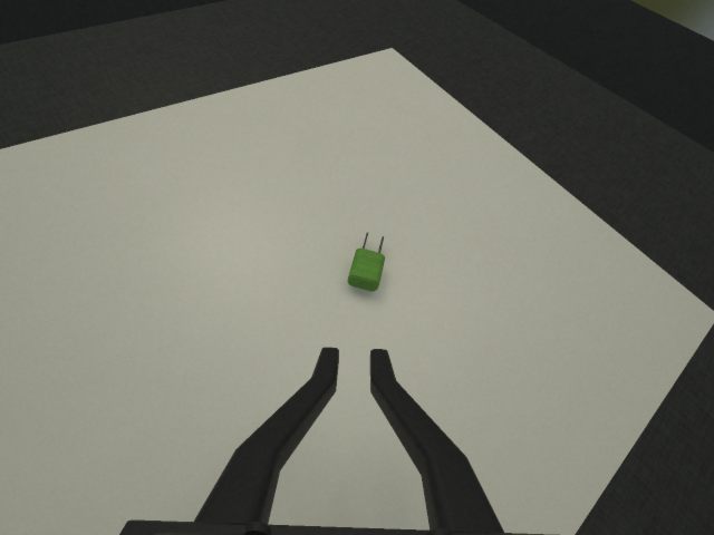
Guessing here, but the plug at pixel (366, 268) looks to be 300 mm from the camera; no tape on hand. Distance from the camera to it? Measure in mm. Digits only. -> 216
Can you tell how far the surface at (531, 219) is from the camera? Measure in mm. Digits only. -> 285
